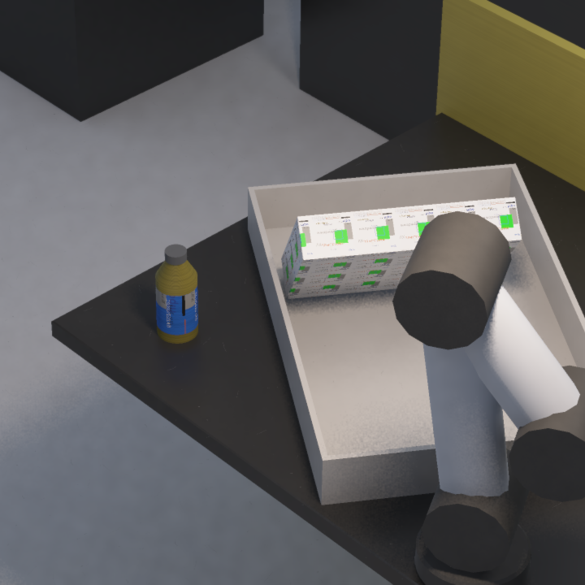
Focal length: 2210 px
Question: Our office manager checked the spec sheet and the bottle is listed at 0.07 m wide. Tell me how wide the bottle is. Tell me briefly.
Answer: The span of the bottle from edge to edge is 0.07 m.

